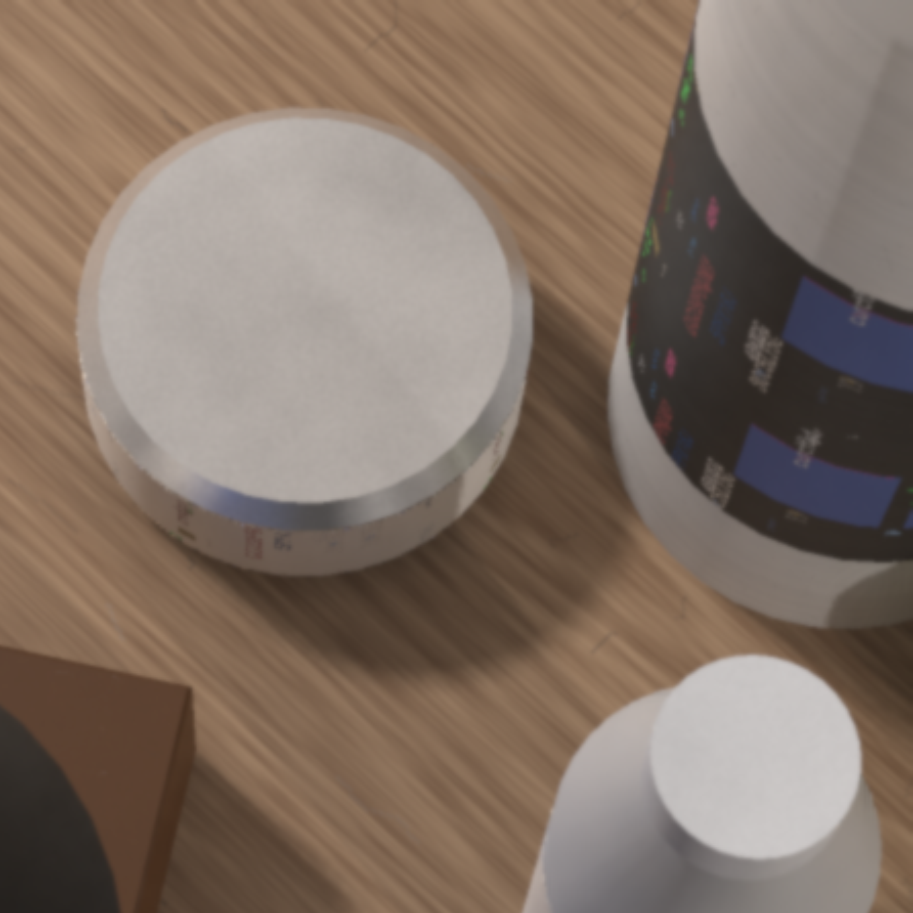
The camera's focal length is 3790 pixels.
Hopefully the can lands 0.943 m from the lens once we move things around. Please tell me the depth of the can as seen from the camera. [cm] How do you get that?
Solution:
Real size ≈ 8.4 cm
Opposite edges: (78, 342), (531, 342)
Size in pixels = 531 - 78 = 453 px
Depth = focal length · real size / size in pixels = 3790 · 8.4 / 453 = 70.3 cm
